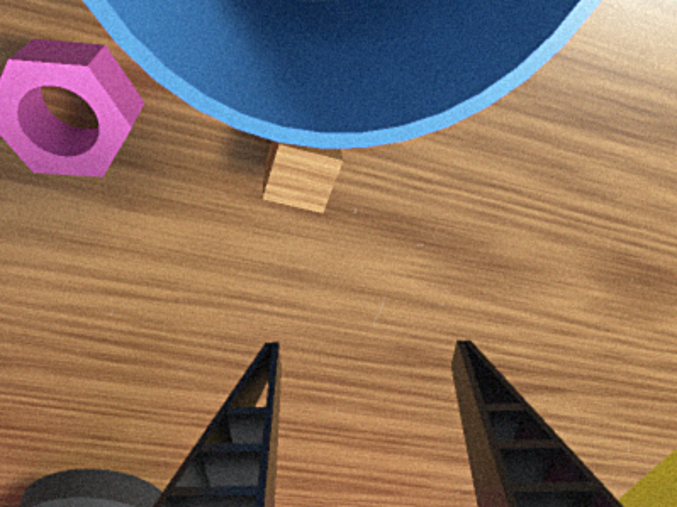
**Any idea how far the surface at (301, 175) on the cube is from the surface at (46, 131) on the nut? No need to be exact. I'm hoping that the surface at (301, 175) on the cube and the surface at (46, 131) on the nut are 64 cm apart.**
That's roughly 9 cm.

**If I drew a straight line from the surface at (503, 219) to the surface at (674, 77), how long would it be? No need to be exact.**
About 8 cm.

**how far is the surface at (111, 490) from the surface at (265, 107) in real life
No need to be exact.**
I get 30 cm.

